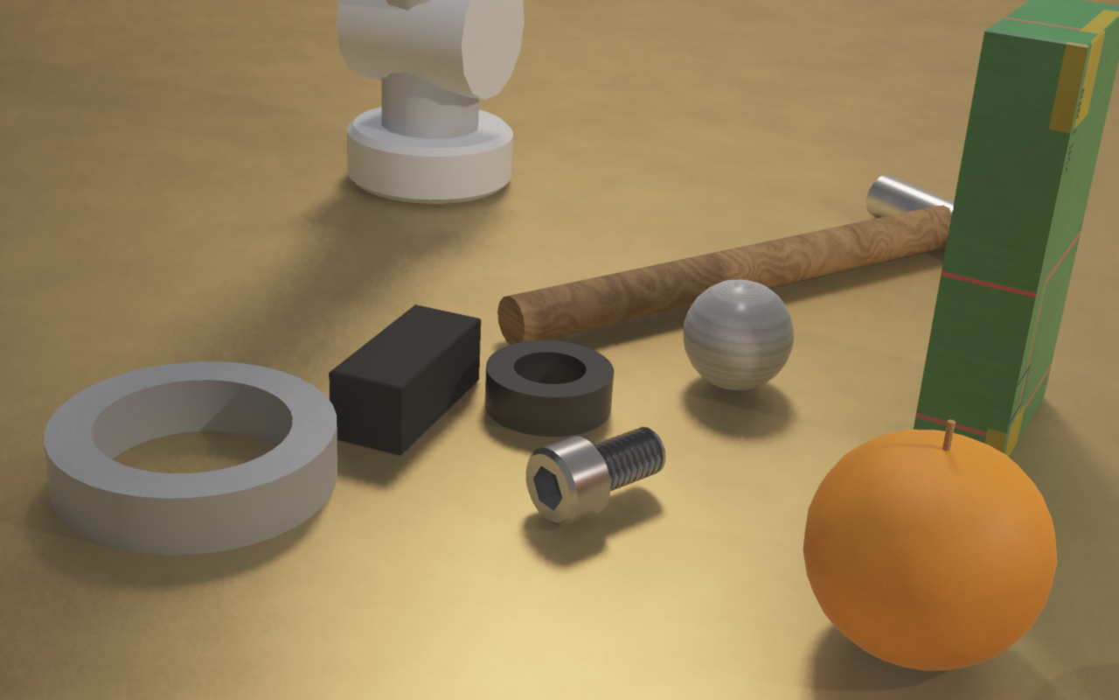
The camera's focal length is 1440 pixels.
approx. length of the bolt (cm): 5.8
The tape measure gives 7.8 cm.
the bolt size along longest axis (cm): 7.8
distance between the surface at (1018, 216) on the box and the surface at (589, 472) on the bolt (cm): 26.5
